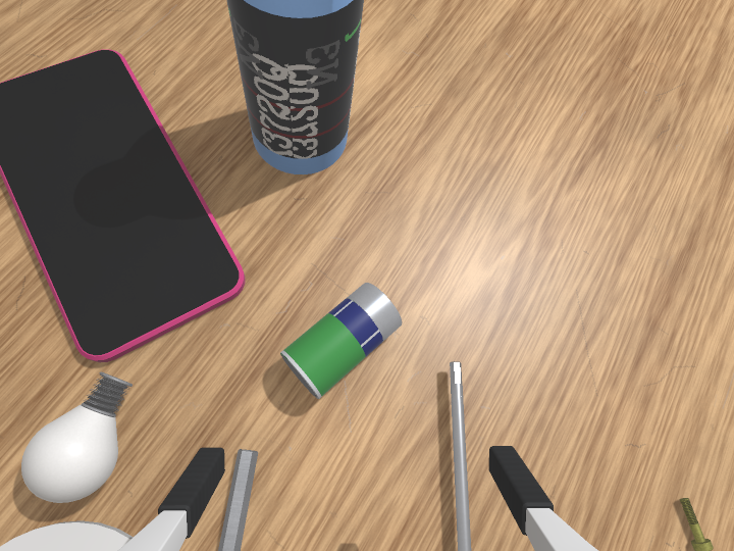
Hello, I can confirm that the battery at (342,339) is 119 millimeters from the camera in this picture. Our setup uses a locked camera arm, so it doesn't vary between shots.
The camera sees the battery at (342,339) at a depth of 119 millimeters.
